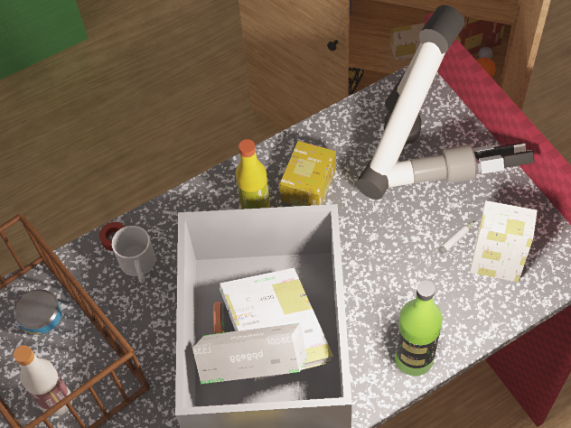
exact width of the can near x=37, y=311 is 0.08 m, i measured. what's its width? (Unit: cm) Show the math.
True size = 8.0 cm (given)
Answer: 8.0 cm
